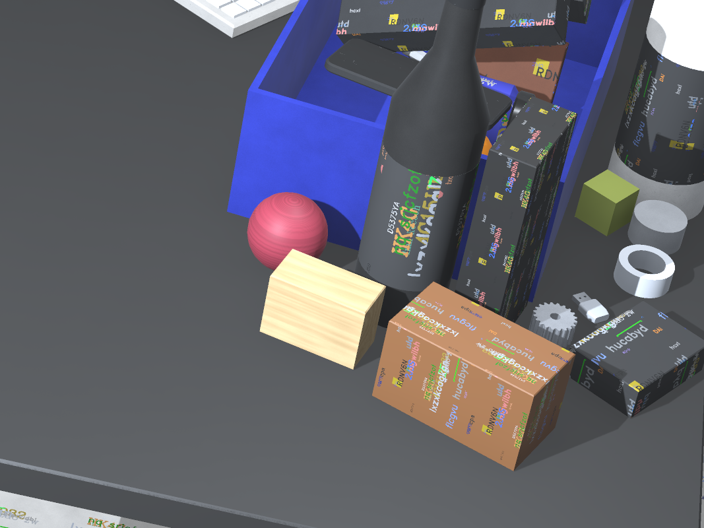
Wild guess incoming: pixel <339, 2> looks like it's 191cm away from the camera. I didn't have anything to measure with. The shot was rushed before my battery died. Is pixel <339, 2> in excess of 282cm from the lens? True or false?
False.
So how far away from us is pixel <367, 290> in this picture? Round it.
201cm.
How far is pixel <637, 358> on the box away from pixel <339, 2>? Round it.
52cm.
